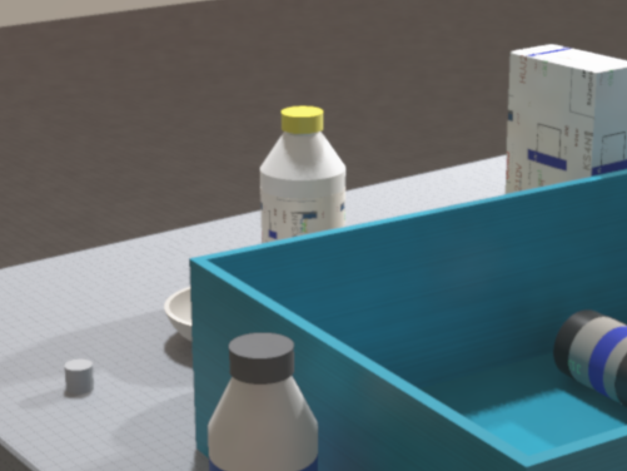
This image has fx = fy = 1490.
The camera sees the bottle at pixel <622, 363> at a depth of 90.9 cm.
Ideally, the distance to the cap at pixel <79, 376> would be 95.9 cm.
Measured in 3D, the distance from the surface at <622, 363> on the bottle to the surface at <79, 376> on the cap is 34.2 cm.
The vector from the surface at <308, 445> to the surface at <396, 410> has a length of 4.4 cm.
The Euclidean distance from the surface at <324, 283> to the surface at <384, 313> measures 5.2 cm.
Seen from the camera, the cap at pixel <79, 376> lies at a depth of 95.6 cm.
